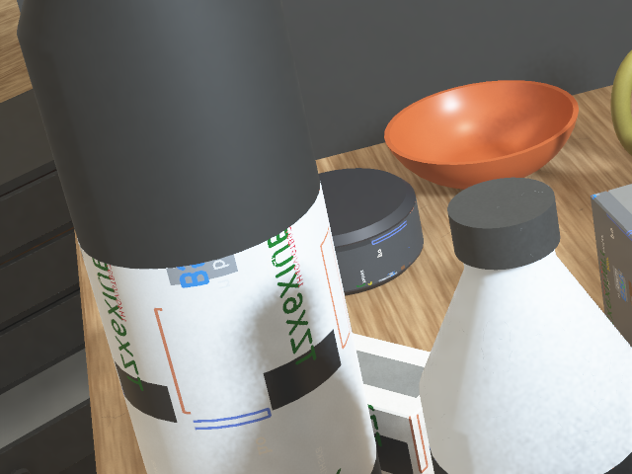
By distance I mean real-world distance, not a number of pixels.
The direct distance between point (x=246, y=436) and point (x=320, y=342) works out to 4.2 cm.
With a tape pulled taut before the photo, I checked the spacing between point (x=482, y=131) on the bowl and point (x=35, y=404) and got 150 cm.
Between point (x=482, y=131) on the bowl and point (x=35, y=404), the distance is 150 cm.
